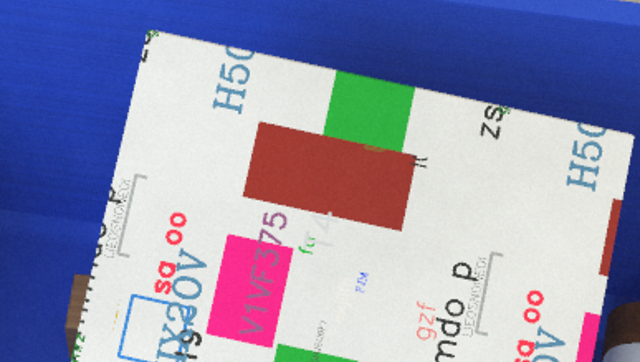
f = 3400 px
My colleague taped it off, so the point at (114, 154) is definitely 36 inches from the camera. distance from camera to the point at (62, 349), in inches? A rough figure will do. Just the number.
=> 36
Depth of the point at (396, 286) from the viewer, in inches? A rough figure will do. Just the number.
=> 30
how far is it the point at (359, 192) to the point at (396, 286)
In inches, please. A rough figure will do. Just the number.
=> 1
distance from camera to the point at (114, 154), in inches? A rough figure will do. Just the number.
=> 36
